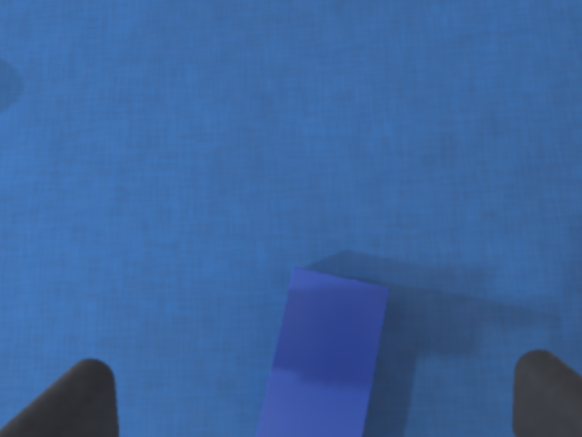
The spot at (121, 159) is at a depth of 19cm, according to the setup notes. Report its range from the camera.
Depth: 19cm.
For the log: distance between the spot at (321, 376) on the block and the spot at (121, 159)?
13cm
